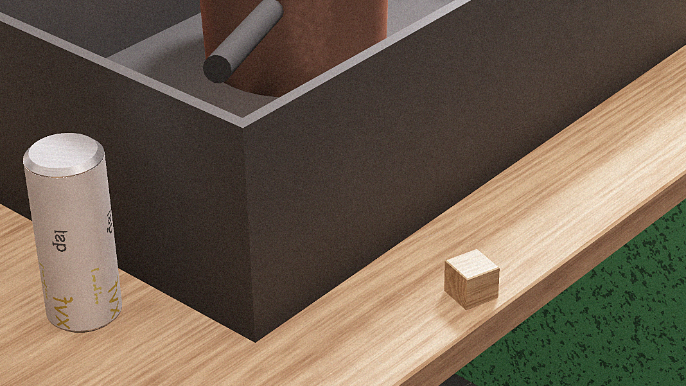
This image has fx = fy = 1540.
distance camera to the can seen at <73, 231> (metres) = 1.015
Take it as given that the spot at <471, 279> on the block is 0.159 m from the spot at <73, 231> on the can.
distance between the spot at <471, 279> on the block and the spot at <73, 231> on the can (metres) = 0.159
